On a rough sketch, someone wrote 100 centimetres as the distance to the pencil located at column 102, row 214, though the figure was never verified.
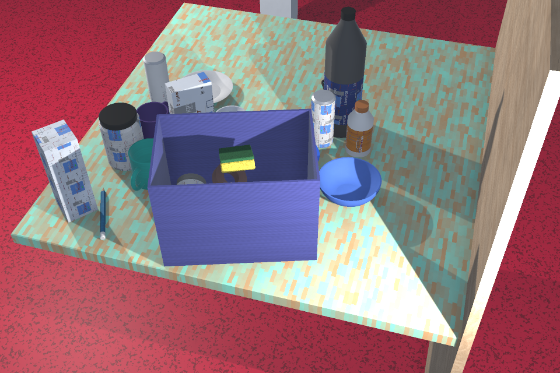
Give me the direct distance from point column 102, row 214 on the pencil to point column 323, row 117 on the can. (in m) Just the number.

0.518

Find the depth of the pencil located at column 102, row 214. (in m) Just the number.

1.418

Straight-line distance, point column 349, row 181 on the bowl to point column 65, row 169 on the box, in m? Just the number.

0.593

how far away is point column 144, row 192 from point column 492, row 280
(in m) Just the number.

0.762

